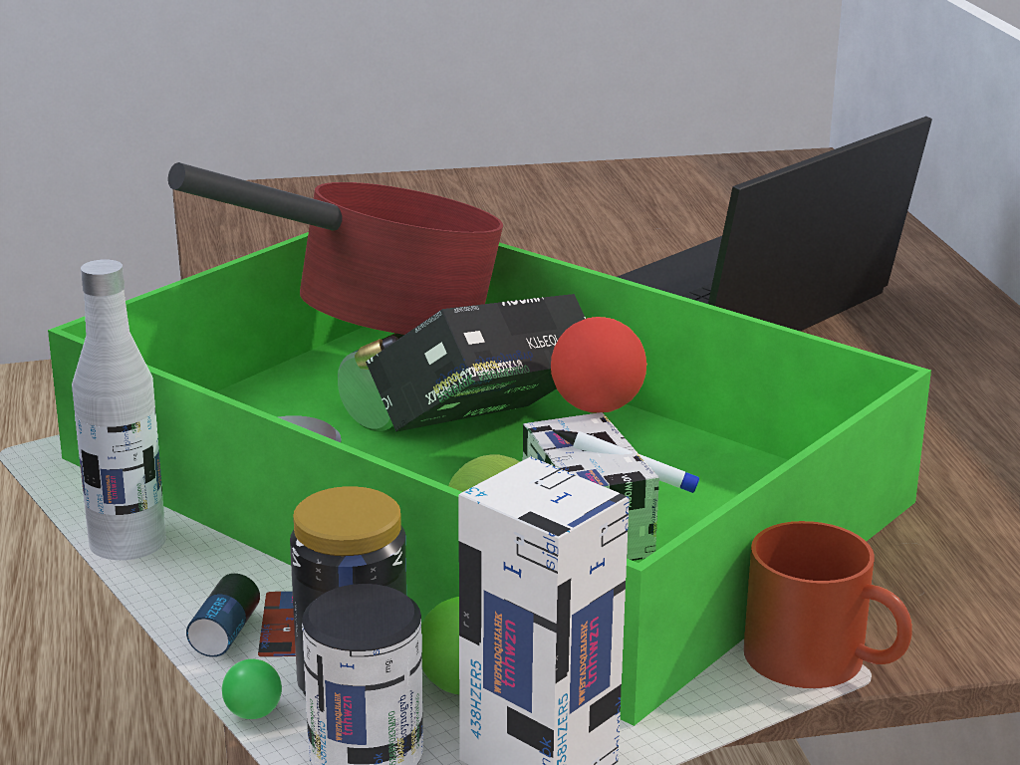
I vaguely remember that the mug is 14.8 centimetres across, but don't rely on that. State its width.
I'd say 11 centimetres.
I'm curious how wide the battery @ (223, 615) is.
Maybe 3.2 centimetres.
